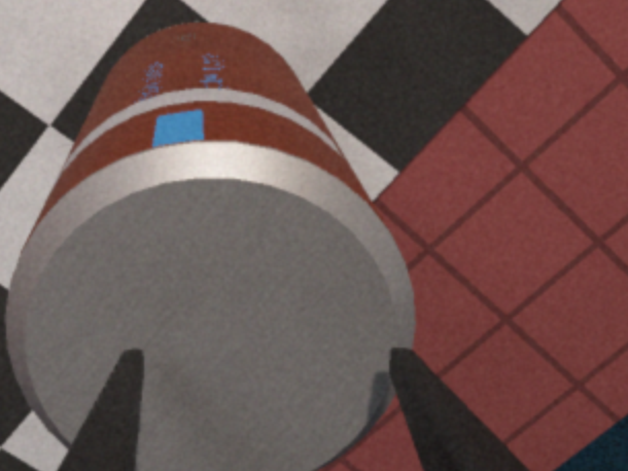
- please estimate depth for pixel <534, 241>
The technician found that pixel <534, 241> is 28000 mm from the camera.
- I think there's been a mix-up: it looks like 263 mm, not 28000 mm.
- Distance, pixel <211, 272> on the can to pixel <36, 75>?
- 132 mm.
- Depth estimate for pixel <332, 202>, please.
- 110 mm.
